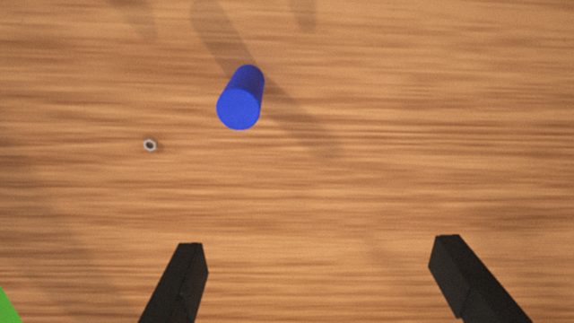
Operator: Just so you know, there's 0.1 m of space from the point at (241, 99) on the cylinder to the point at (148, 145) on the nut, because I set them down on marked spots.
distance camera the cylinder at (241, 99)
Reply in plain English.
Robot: 0.123 m from the camera.
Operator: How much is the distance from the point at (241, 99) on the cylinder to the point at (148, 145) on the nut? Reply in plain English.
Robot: 0.1 m, as you mentioned.
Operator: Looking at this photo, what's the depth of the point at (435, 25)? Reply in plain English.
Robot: Depth: 0.164 m.
